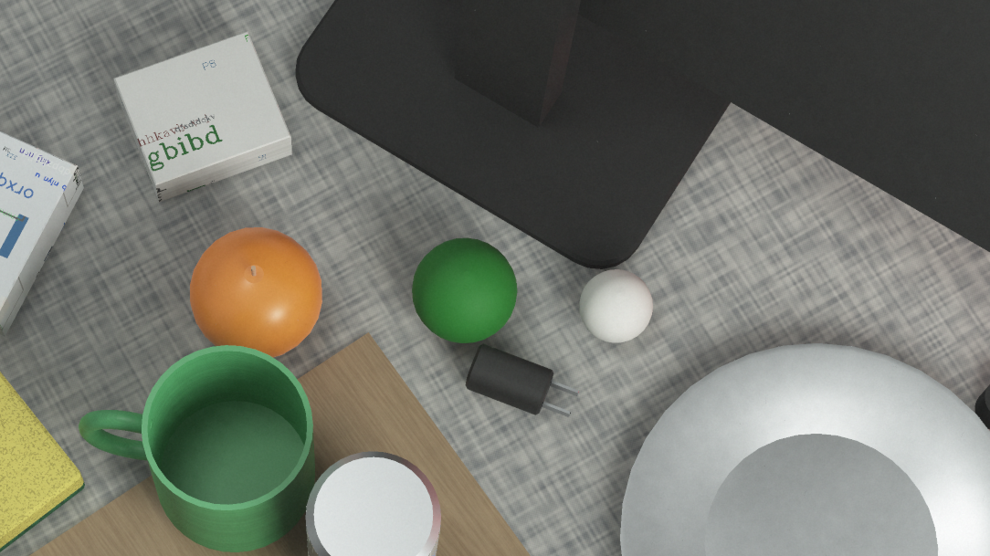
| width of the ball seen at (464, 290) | 0.2 feet. |
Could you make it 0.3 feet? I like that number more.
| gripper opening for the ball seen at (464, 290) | 0.2 feet. |
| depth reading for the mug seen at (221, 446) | 4.4 feet. |
